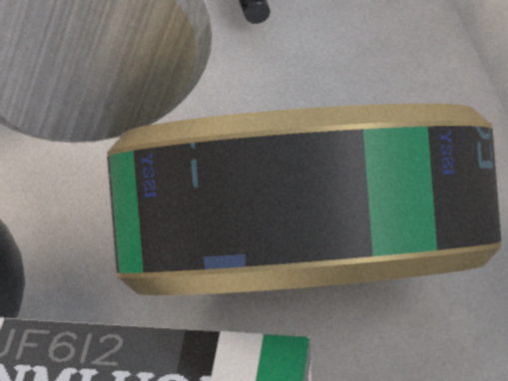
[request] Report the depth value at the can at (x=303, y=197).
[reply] 10.7 in
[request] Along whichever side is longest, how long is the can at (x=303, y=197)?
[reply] 3.2 in
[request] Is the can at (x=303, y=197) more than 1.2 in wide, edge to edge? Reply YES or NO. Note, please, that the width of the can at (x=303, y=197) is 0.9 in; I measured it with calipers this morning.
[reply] NO
